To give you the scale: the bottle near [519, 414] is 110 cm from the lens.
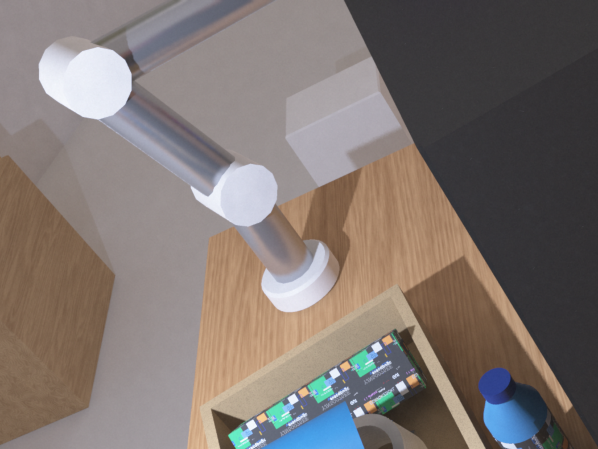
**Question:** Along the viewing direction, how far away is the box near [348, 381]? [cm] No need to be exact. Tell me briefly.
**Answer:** 130 cm.

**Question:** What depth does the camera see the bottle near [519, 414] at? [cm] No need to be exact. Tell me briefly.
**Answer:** 110 cm.

